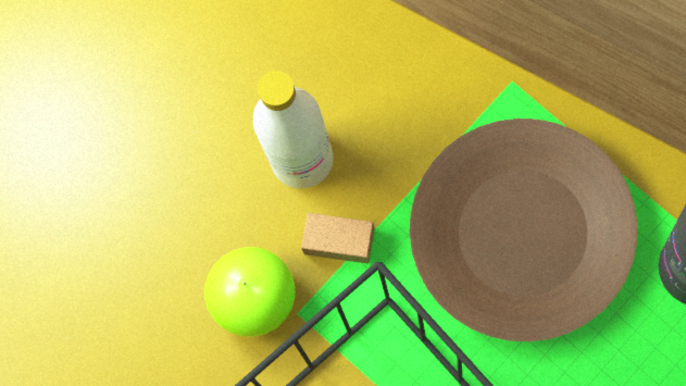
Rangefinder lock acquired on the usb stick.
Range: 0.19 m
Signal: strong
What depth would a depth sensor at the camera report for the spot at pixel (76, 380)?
1.64 m
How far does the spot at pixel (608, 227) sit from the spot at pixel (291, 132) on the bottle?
0.33 m
